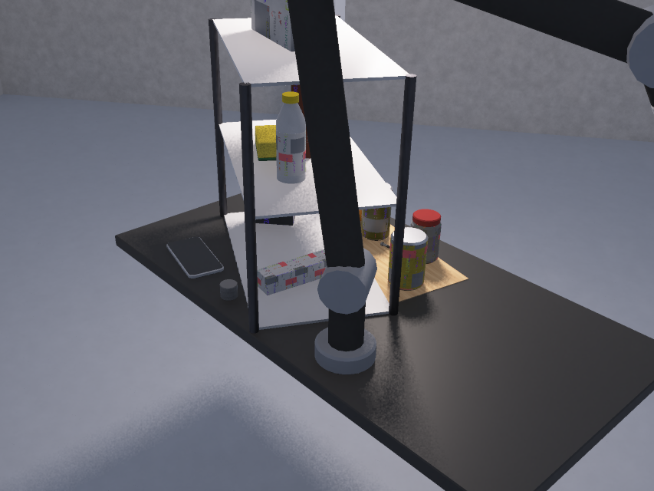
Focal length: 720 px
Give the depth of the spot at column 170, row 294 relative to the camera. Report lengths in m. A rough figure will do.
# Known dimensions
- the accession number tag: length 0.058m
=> ~2.81m
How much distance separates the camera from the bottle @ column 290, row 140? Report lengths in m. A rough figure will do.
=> ~1.29m
